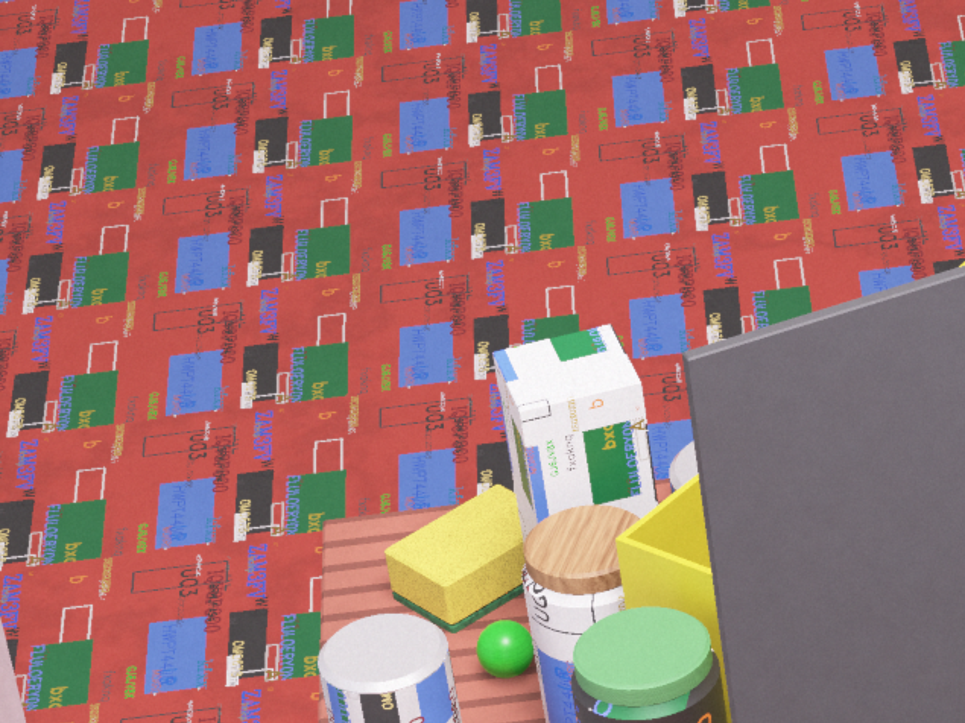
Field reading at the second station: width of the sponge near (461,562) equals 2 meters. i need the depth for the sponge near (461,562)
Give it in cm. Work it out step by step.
2 meters can't be right, so I'll go by the picture.
Real size: about 8.5 cm
Opposite edges: (401, 602), (520, 532)
Size in pixels = sqrt((520 - 401)^2 + (602 - 532)^2) = 138 px
Focal length: about 4680 px
Depth = focal length * real size / size in pixels = 4680 * 8.5 / 138 = 288.3 cm
